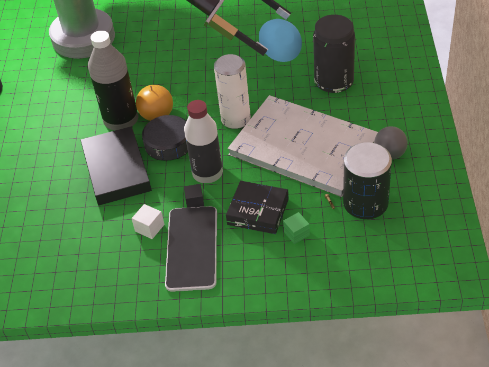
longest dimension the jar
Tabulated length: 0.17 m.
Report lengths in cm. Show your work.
Actual span = 17.0 cm (from the question)
Answer: 17.0 cm
